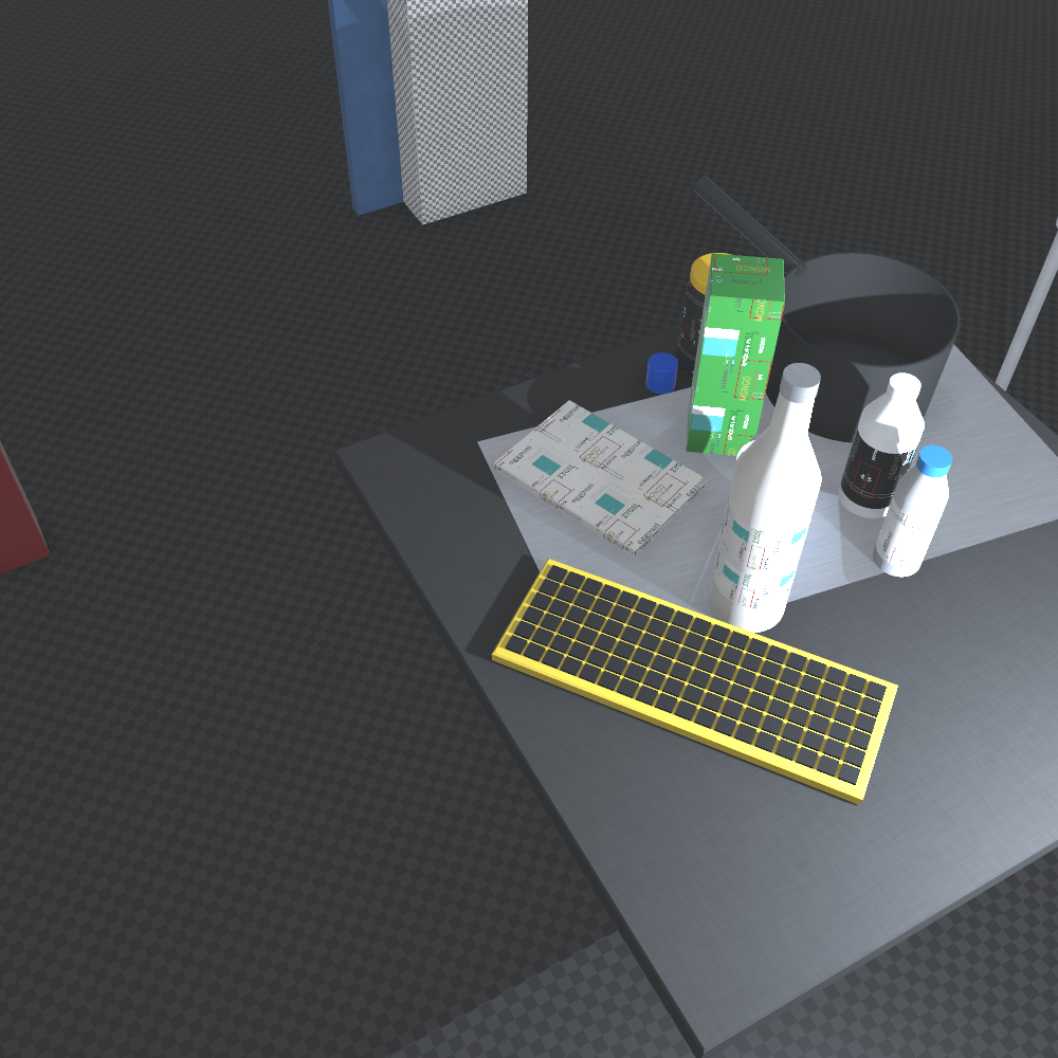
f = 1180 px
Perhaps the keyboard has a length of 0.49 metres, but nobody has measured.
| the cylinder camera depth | 1.348 metres |
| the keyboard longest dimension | 0.355 metres |
